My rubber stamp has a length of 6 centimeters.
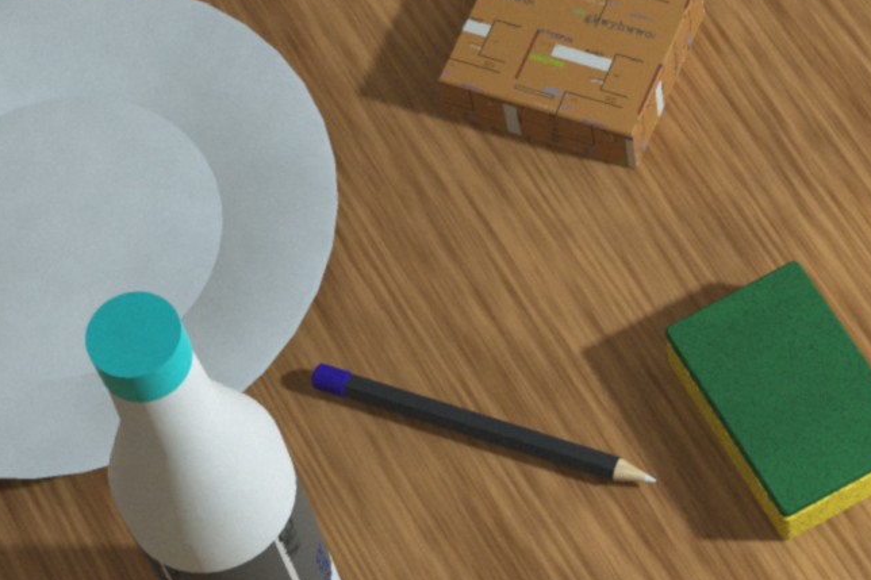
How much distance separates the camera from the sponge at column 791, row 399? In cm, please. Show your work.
True size: about 9.5 cm
Opposite edges: (726, 296), (859, 500)
Apparent size = sqrt((859 - 726)^2 + (500 - 296)^2) = 244 px
Focal length: about 2780 px
Distance = focal length * true size / apparent size = 2780 * 9.5 / 244 = 108.2 cm
